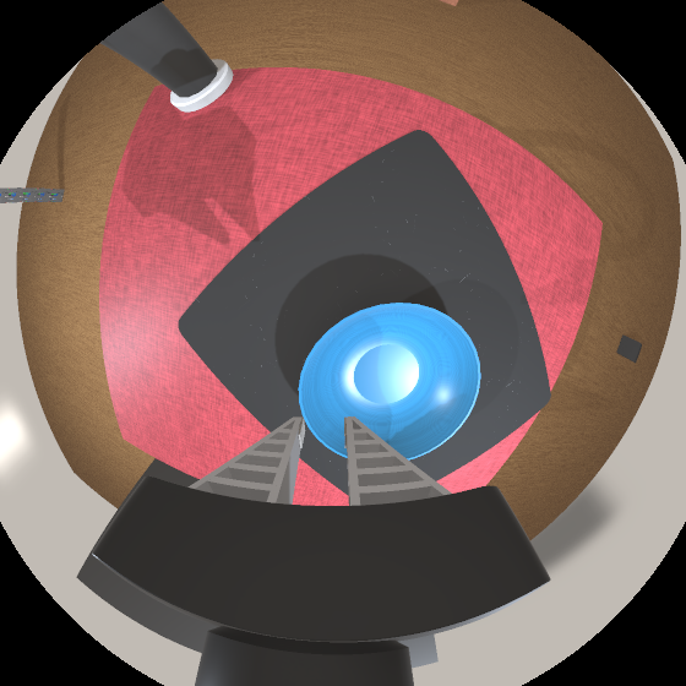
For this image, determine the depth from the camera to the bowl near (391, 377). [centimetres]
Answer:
It's roughly 27.6 centimeters from the lens.
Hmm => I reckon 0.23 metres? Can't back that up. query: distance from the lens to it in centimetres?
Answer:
Its depth is about 27.6 centimeters.
